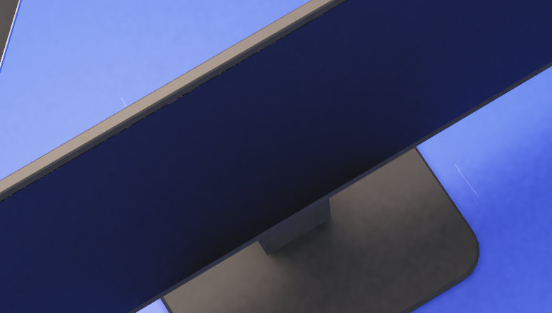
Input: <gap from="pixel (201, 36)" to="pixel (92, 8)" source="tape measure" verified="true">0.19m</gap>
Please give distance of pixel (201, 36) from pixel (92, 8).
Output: 0.19m
